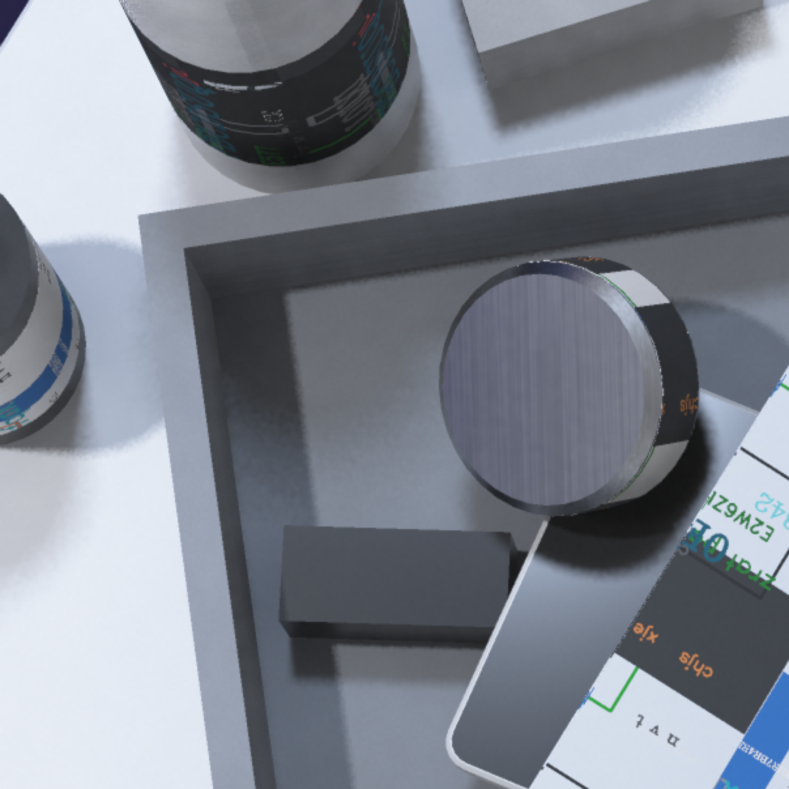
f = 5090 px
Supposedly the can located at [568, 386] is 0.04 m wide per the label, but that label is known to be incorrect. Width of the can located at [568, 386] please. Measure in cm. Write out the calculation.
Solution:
Distance ≈ 169.5 cm
Opposite edges: (440, 400), (698, 372)
Apparent size = √((698 − 440)² + (400 − 372)²) = 260 px
Physical size = distance × apparent size / focal length = 169.5 × 260 / 5090 = 8.7 cm
